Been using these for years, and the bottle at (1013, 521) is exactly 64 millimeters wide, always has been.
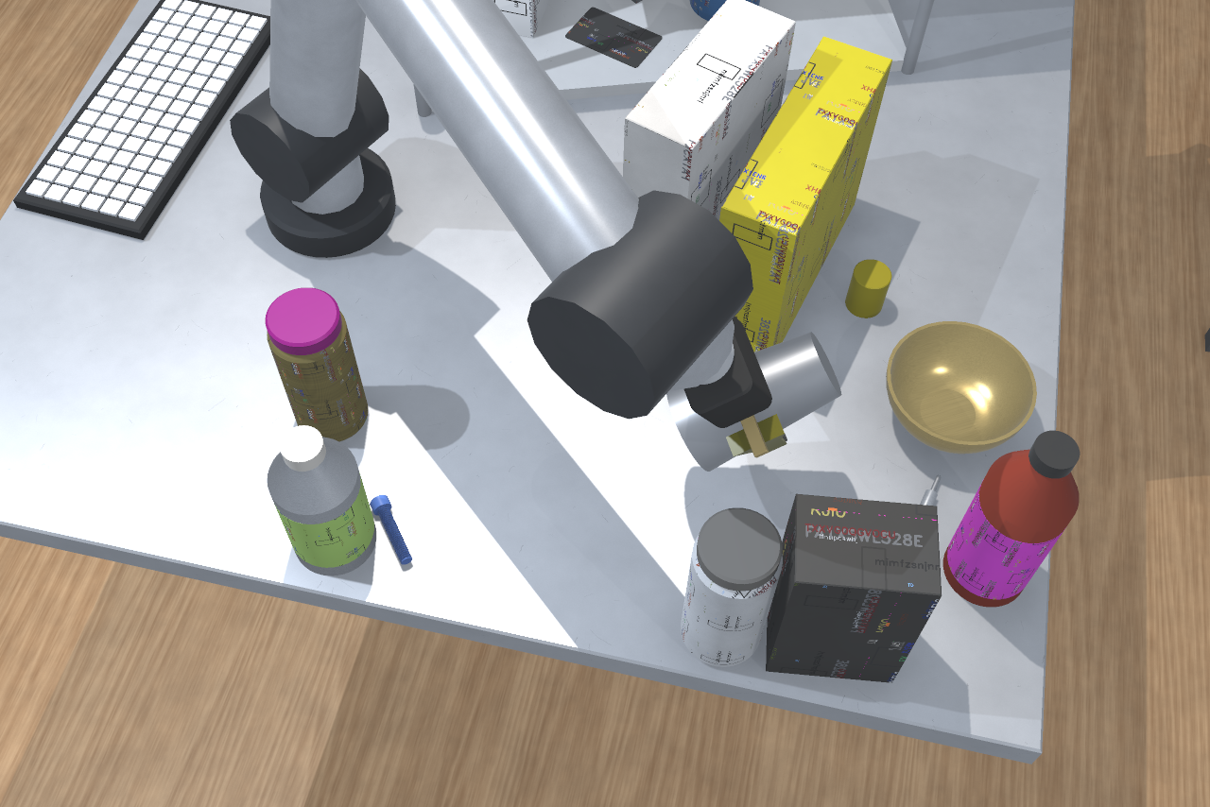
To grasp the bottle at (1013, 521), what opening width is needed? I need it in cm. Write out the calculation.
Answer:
Actual size ≈ 6.4 cm (given)
There's nothing to calculate: the width is 6.4 cm.
